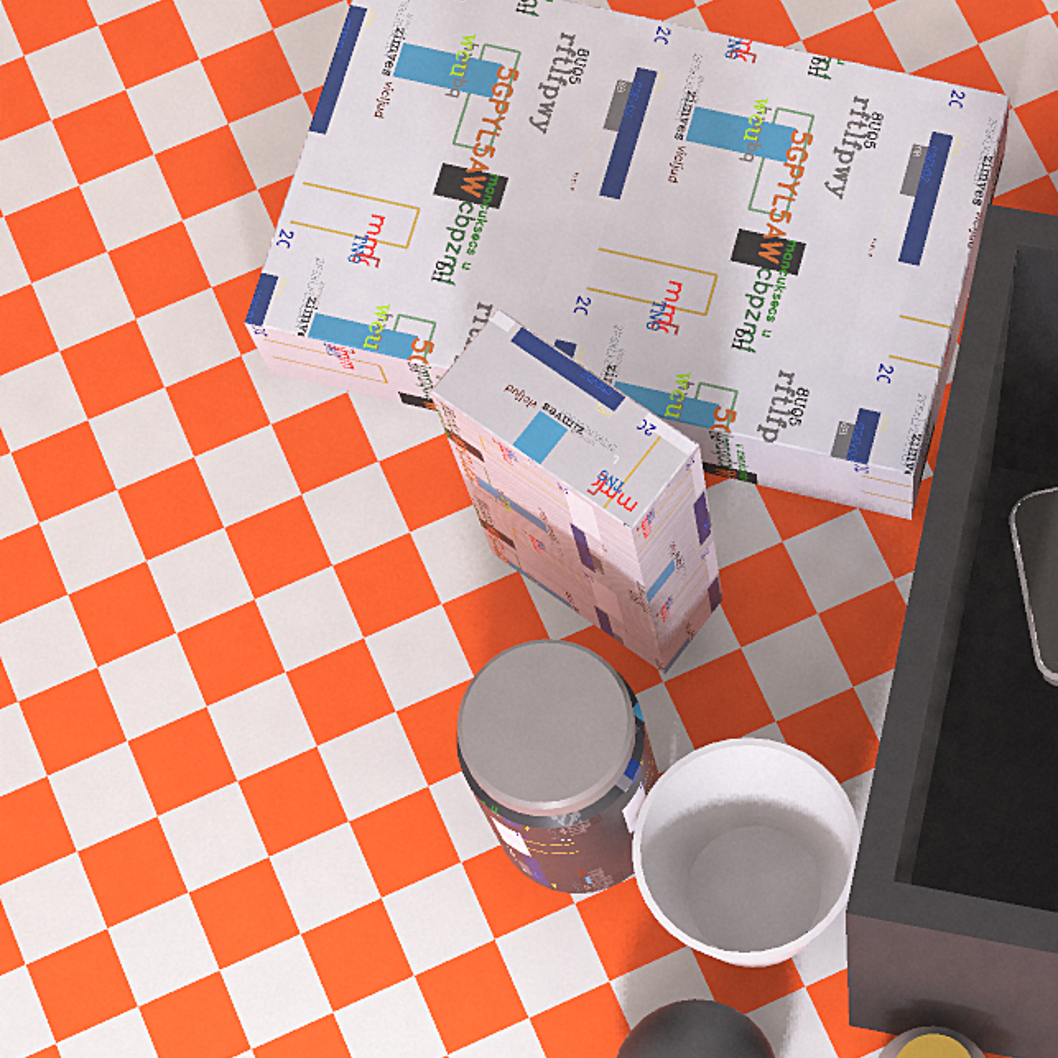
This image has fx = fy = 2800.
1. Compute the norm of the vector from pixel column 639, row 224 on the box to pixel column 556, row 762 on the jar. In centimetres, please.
approximately 26.9 centimetres
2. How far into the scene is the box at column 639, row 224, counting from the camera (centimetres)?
approximately 117.1 centimetres
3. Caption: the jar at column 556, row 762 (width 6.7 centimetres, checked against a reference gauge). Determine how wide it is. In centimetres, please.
6.7 centimetres
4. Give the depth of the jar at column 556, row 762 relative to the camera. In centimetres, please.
approximately 101.5 centimetres
